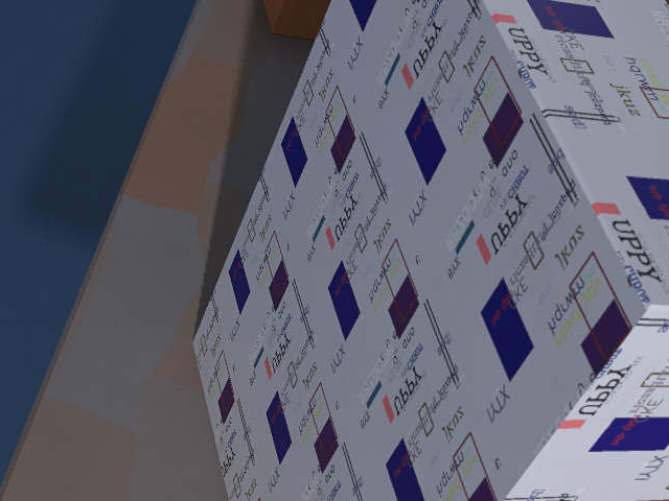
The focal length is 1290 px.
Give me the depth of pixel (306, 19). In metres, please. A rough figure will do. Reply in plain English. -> In camera coordinates, pixel (306, 19) has a depth of 0.63 m.
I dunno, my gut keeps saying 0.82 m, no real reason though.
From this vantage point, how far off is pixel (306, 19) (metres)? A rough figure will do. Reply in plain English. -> Measured from the camera, pixel (306, 19) is 0.63 m away.
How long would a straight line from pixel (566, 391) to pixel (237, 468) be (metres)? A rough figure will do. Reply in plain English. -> Between pixel (566, 391) and pixel (237, 468), the distance is 0.19 m.
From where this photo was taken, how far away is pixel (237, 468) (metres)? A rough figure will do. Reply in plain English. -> Seen from the camera, pixel (237, 468) lies at a depth of 0.43 m.
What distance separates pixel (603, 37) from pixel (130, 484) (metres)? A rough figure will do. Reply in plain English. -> As the crow flies, pixel (603, 37) to pixel (130, 484) is 0.22 m.
